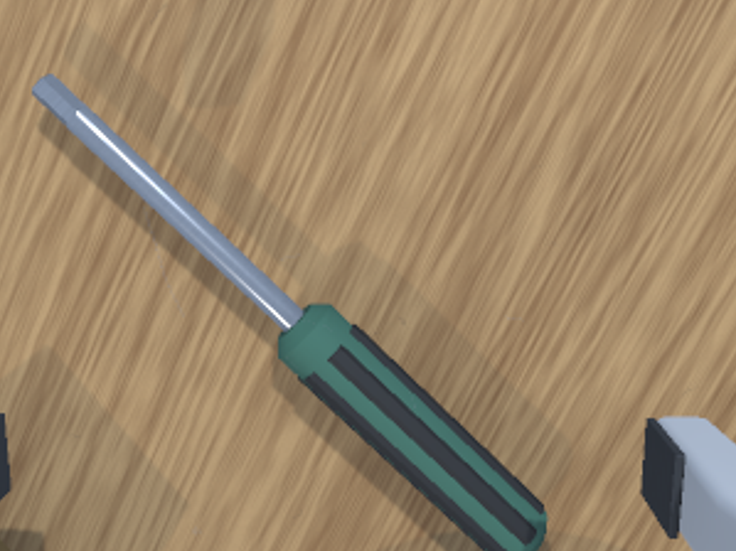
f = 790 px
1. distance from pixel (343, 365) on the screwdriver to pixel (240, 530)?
0.059 meters
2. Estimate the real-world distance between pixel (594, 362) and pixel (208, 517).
0.104 meters
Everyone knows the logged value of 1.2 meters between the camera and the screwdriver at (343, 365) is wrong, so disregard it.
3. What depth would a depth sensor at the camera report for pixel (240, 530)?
0.203 meters
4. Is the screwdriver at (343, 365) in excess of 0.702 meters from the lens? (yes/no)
no
